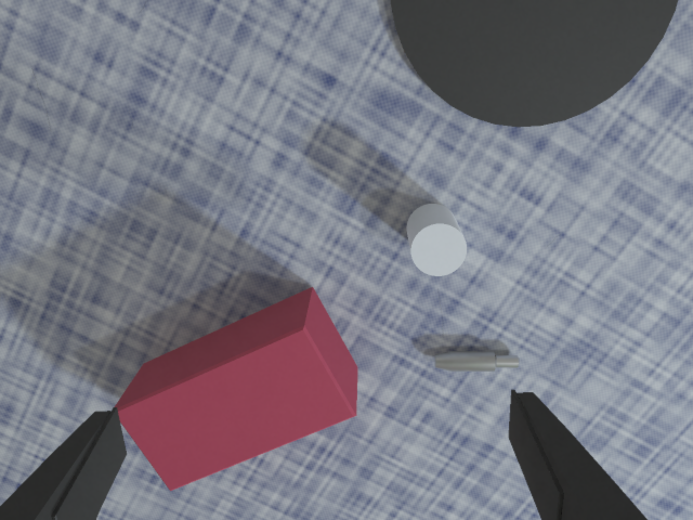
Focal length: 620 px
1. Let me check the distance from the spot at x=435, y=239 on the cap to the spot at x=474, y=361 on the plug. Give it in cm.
6.8 centimeters
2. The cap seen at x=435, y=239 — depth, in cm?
22.8 centimeters
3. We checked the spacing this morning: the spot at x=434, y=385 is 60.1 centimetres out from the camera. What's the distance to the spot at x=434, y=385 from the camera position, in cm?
60.1 centimeters
